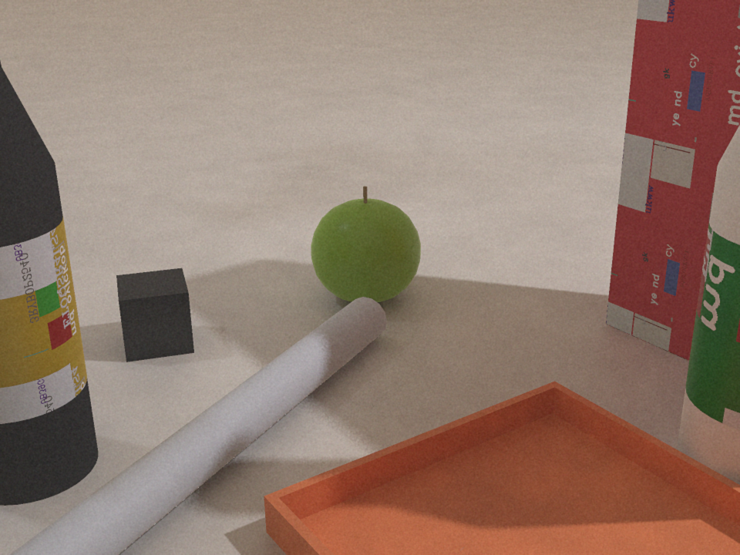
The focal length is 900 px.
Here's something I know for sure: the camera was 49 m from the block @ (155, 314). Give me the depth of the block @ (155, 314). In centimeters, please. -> I think there's been a mix-up: it looks like 49.4 centimetres, not 49 m.
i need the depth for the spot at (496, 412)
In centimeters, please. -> around 41.5 centimetres
